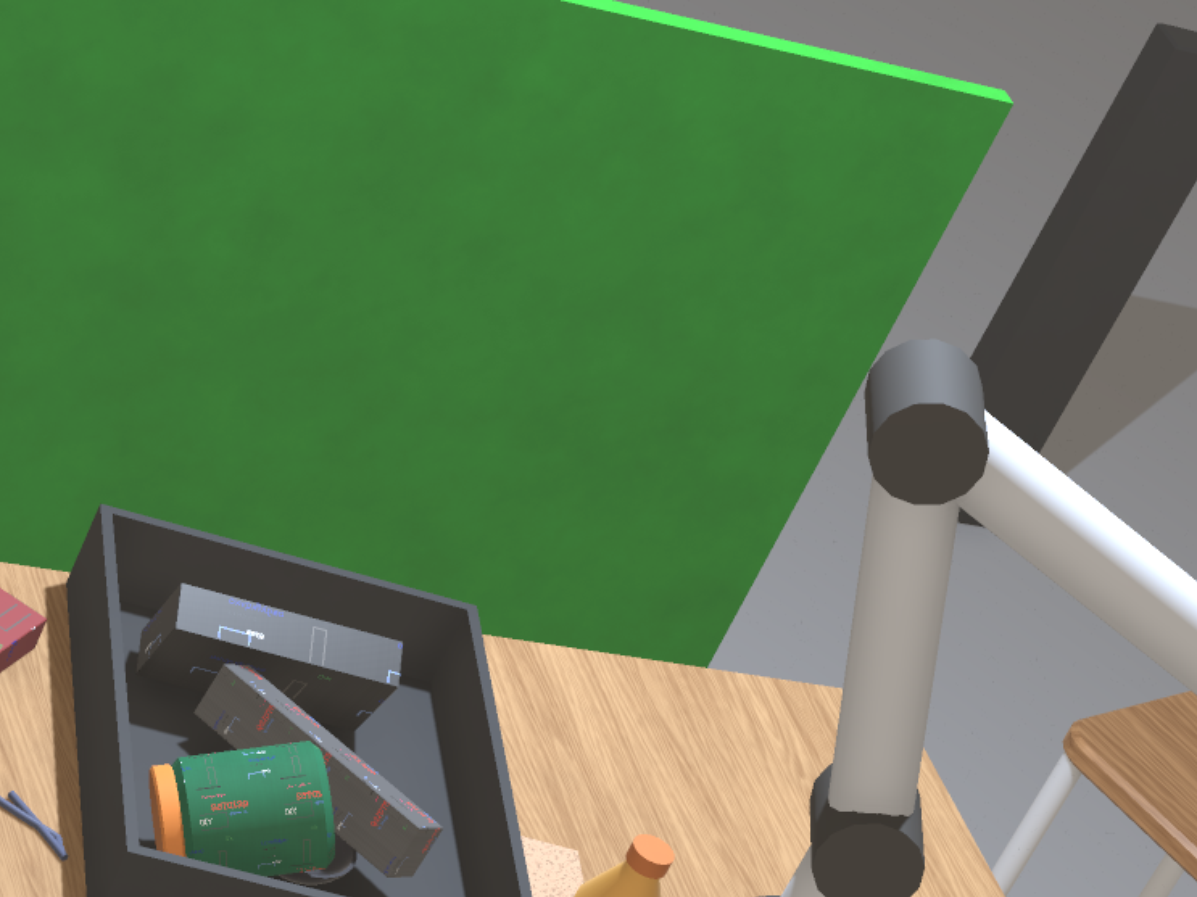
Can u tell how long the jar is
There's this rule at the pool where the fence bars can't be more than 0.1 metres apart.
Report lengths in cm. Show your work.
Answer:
Distance from the camera ≈ 288.6 cm
Endpoints: (153, 825), (330, 803)
Apparent size = √((330 − 153)² + (825 − 803)²) = 178 px
Focal length ≈ 4300 px
Real size = distance from the camera × apparent size ÷ focal length = 288.6 × 178 ÷ 4300 = 11.9 cm
